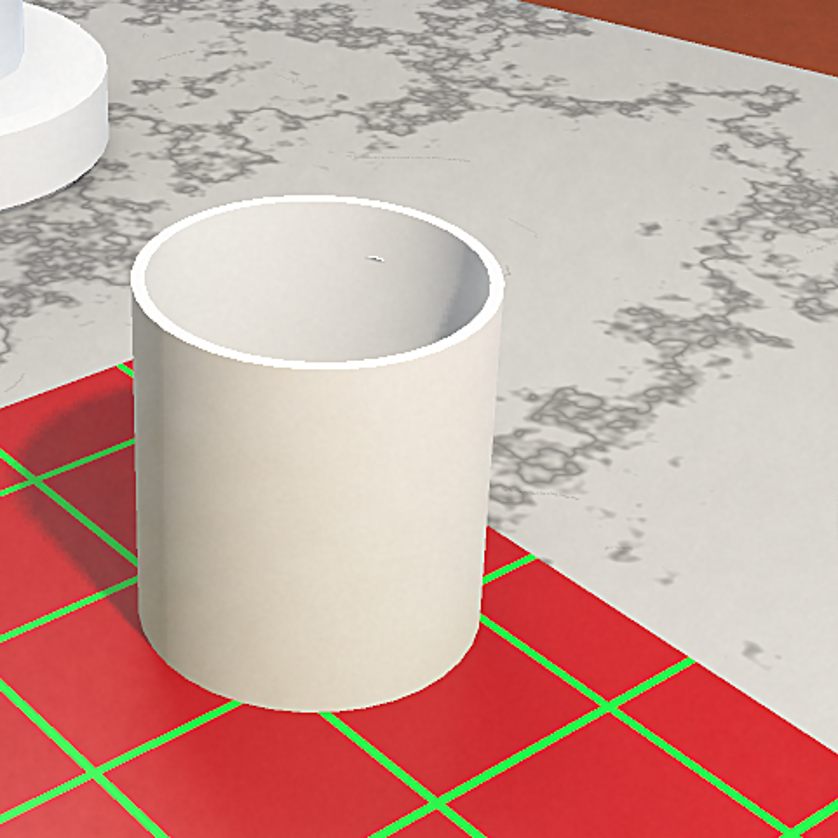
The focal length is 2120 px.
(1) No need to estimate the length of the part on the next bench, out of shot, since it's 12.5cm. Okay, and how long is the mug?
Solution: 12.5cm
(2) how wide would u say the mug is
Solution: 8.1cm
